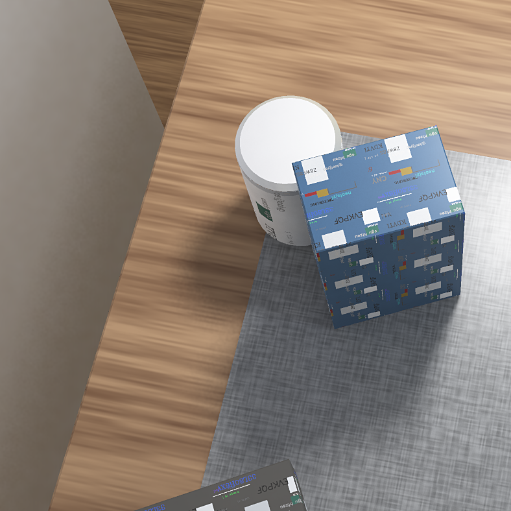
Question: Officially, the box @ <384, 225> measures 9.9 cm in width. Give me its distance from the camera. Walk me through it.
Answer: Physical size ≈ 9.9 cm (as stated)
Edge pixels: (311, 246), (462, 205)
Apparent size = √((462 − 311)² + (246 − 205)²) = 156 px
Focal length ≈ 1270 px
Distance from the camera = focal length × physical size / apparent size = 1270 × 9.9 / 156 = 80.6 cm
